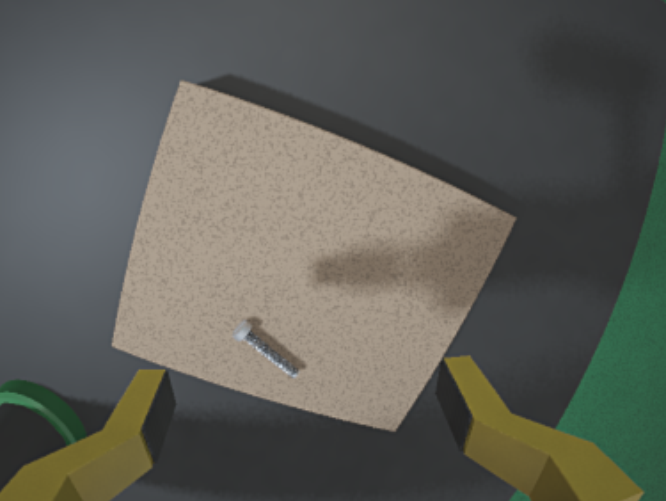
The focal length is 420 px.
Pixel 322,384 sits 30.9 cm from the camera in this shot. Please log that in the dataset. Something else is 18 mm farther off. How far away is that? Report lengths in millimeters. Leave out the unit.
327

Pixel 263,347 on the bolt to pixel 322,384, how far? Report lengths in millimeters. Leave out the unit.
61

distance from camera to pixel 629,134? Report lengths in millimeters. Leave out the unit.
313

